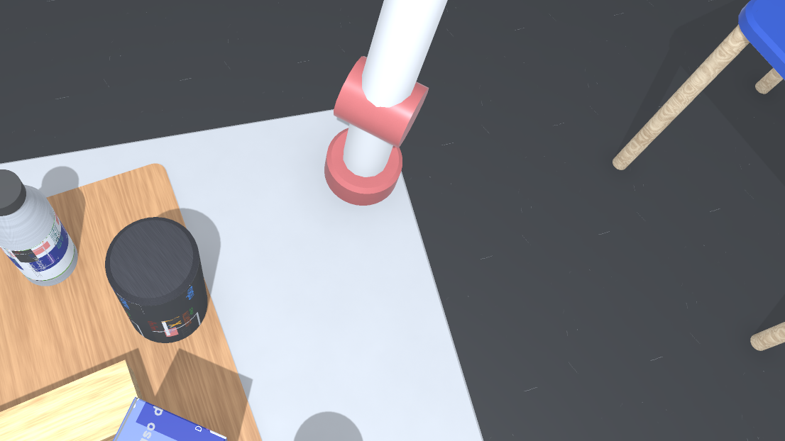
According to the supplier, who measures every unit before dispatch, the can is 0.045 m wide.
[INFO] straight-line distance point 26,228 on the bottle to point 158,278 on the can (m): 0.077
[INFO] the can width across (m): 0.045
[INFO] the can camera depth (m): 0.392
